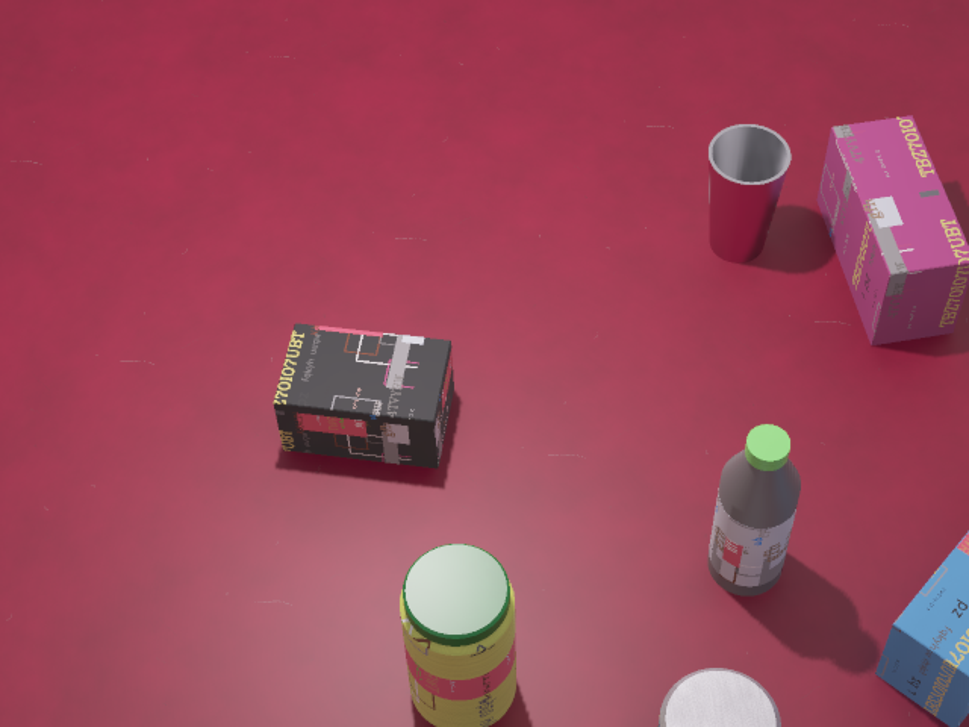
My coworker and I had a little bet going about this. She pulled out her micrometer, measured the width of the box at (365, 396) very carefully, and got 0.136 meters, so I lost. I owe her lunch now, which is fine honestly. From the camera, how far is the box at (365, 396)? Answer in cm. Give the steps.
Physical size = 13.6 cm, as given
Opposite edges: (279, 385), (450, 405)
Size in pixels = √((450 - 279)² + (405 - 385)²) = 172 px
Focal length ≈ 1760 px
Distance = focal length × physical size / size in pixels = 1760 × 13.6 / 172 = 139.2 cm
